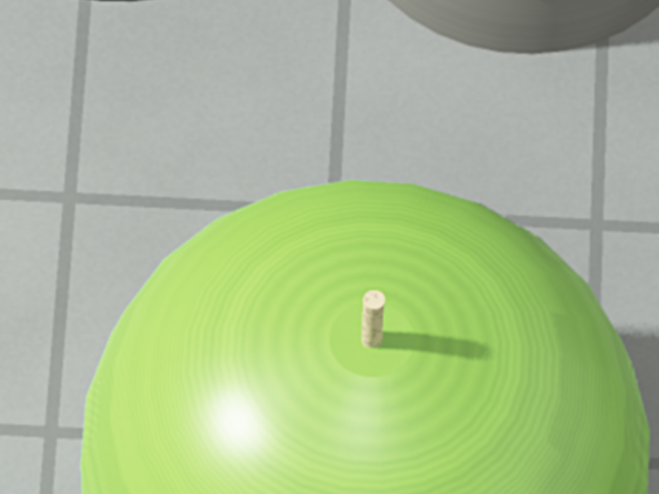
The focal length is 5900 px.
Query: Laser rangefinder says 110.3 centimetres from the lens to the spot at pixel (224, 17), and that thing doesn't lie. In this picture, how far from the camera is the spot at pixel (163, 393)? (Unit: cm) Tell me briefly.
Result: Depth: 97.7 centimetres.
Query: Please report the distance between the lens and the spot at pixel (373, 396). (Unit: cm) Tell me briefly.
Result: The depth is 96.5 centimetres.
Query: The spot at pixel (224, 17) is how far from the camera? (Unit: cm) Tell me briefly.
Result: Using the given value, 110.3 centimetres.
